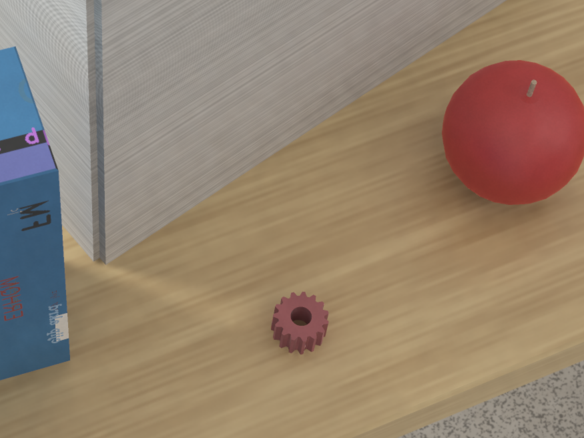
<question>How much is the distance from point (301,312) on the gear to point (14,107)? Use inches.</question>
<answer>around 7.8 inches</answer>
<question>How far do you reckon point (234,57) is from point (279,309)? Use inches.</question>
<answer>around 4.8 inches</answer>
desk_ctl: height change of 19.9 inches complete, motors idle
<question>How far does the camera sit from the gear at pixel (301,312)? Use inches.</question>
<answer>around 29.7 inches</answer>
